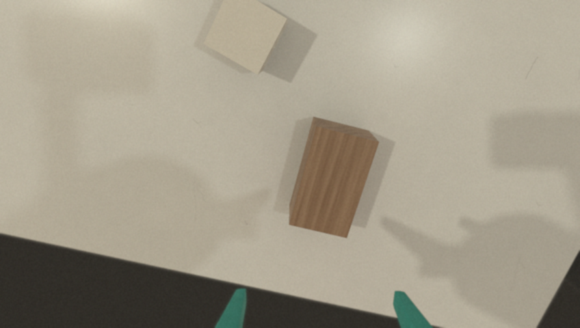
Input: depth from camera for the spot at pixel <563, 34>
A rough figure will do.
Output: about 8 inches
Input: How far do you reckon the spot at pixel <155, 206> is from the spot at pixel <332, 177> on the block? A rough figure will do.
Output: about 5 inches
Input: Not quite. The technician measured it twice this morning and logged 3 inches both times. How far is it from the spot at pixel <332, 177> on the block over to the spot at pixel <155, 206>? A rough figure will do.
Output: 3 inches
